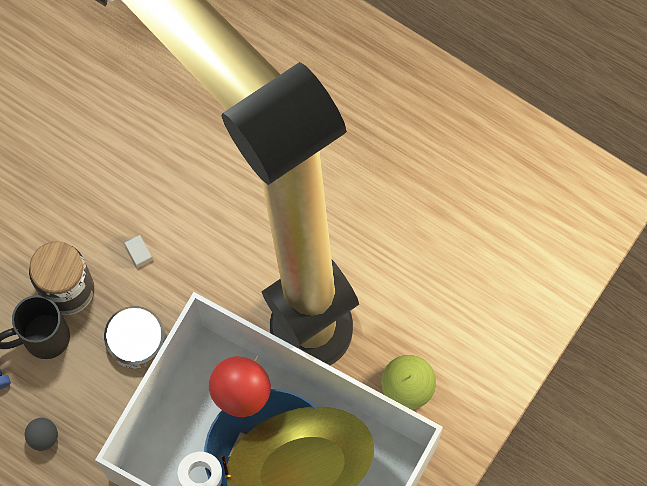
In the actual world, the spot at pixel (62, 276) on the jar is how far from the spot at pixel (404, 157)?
That's roughly 0.5 m.
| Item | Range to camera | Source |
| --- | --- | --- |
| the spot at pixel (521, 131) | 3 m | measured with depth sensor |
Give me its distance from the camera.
It's 3 m, as stated.
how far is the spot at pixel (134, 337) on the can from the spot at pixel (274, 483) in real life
Straight line: 0.3 m.
